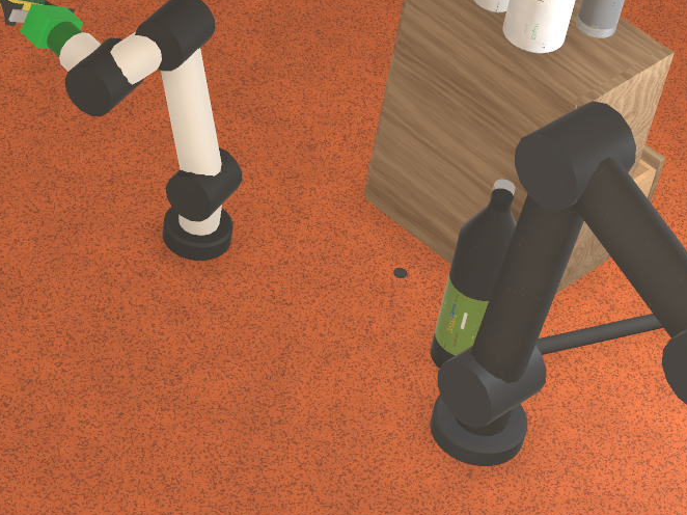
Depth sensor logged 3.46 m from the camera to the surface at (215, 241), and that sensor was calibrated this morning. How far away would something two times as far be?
6.92 m.
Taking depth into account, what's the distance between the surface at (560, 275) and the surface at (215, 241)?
0.66 m.
